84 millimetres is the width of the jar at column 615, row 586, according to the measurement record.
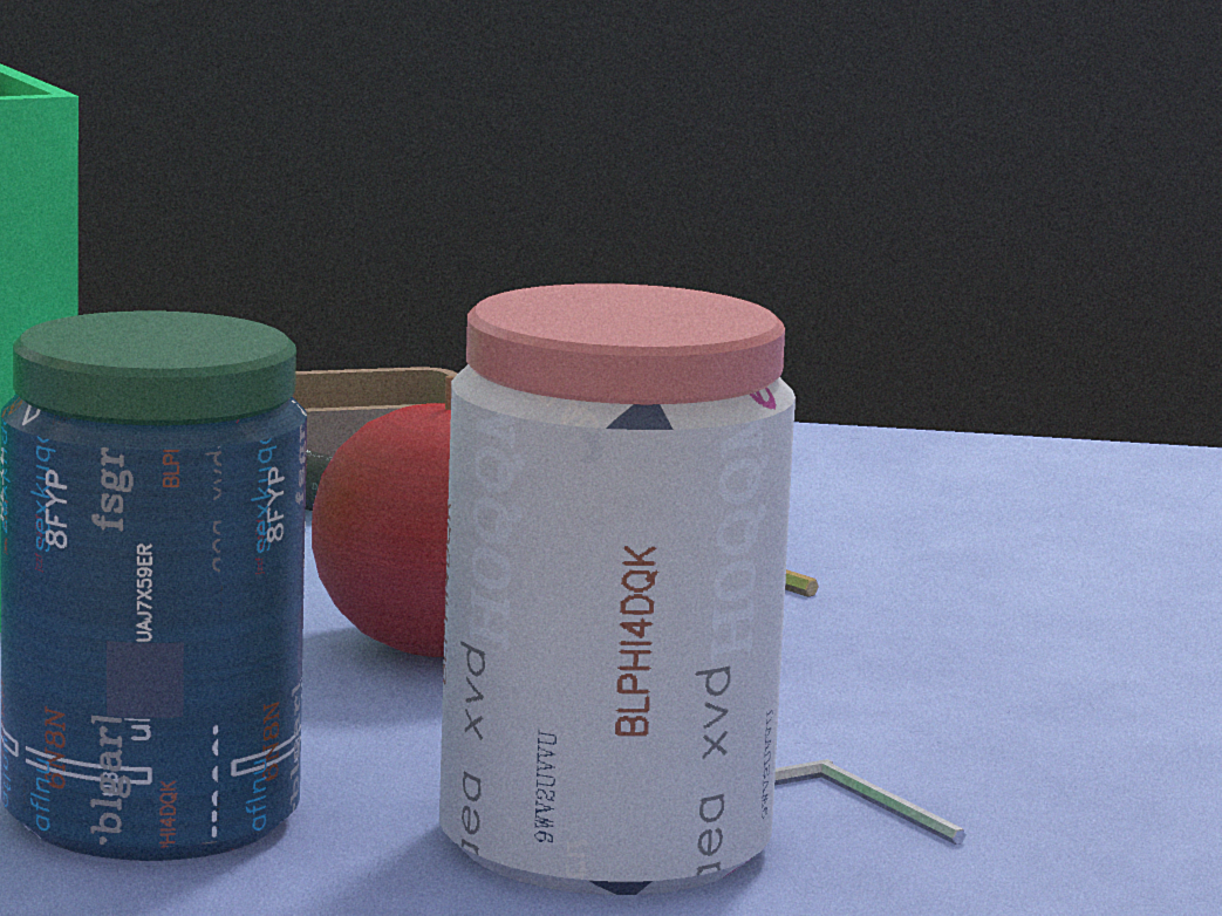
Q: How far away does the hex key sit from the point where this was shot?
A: 960 millimetres
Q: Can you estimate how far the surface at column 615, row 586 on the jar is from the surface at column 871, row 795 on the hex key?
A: 135 millimetres
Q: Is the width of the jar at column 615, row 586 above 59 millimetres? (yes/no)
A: yes
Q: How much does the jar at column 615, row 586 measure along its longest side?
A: 156 millimetres
